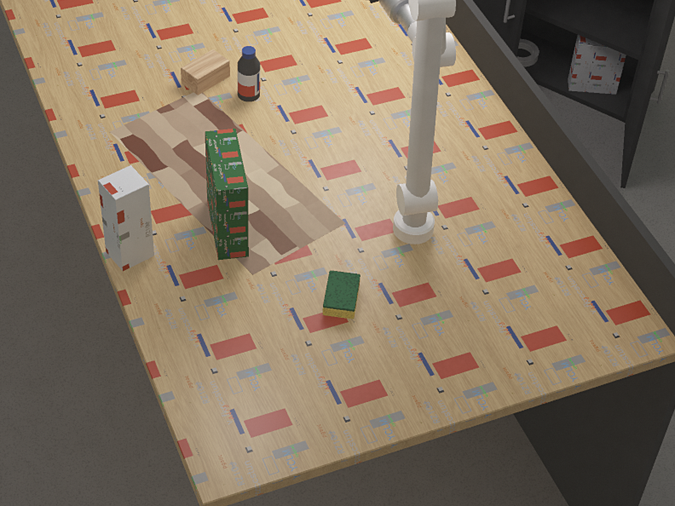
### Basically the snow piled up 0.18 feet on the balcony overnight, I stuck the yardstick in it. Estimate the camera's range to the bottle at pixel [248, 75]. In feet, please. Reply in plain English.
The camera sees the bottle at pixel [248, 75] at a depth of 9.9 feet.

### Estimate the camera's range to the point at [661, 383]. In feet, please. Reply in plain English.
In camera coordinates, the point at [661, 383] has a depth of 9.1 feet.

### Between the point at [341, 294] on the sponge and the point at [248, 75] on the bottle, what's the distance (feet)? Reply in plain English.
The Euclidean distance from the point at [341, 294] on the sponge to the point at [248, 75] on the bottle measures 2 feet.

